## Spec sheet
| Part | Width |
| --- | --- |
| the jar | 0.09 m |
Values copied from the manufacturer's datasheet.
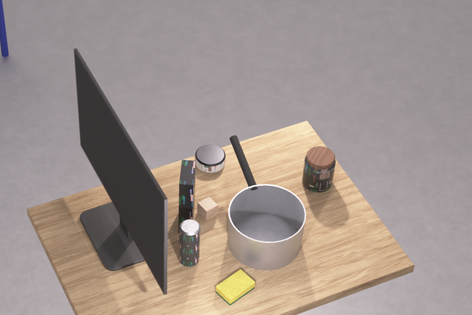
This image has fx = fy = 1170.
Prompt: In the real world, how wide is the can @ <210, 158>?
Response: 0.09 m

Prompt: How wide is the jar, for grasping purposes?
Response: 0.09 m

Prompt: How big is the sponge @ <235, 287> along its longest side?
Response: 0.1 m

